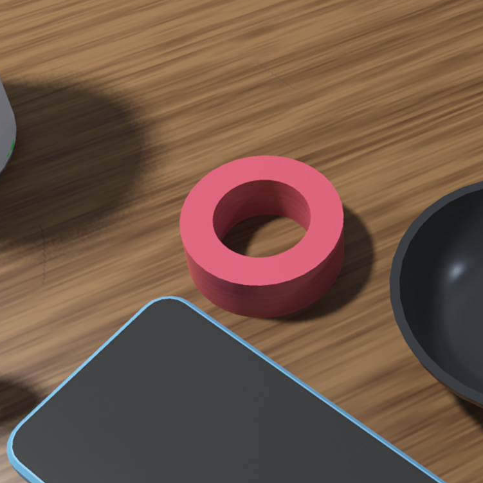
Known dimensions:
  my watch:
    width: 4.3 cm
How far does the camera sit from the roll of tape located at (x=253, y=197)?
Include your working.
True size: about 5.2 cm
Endpoints: (182, 240), (343, 233)
Size in the image = sqrt((343 - 182)^2 + (240 - 233)^2) = 161 px
Focal length: about 1070 px
Depth = focal length * true size / size in the image = 1070 * 5.2 / 161 = 34.6 cm
